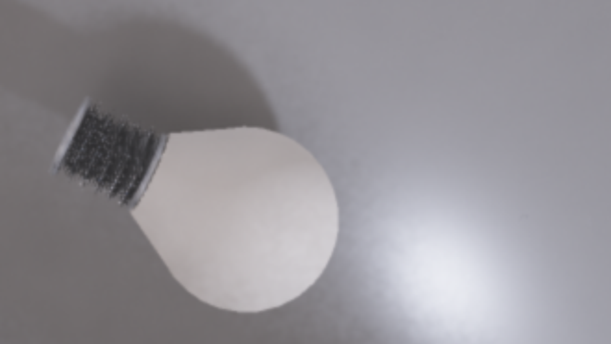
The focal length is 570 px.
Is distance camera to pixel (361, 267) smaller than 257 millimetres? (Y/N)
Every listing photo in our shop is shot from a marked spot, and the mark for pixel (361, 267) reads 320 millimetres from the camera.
N.
